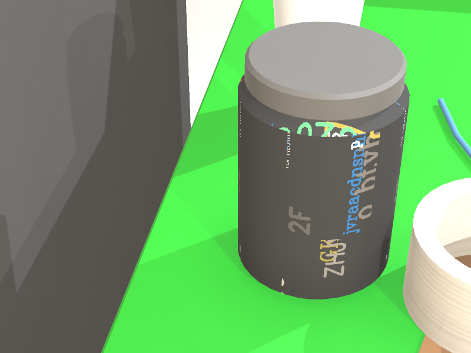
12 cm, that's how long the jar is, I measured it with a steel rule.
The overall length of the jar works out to 12 cm.
